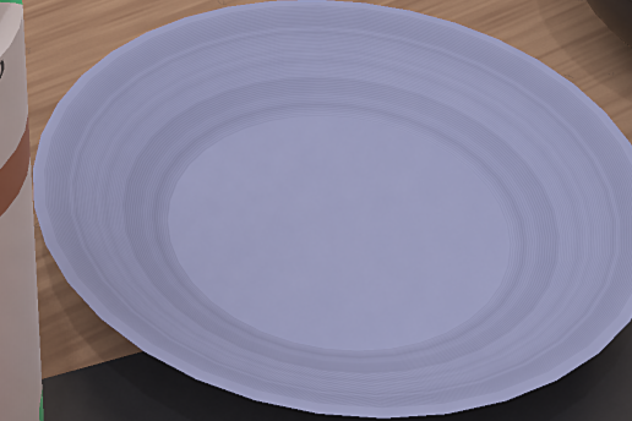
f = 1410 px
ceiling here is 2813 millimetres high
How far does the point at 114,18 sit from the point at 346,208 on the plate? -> 124 millimetres
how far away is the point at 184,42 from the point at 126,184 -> 60 millimetres
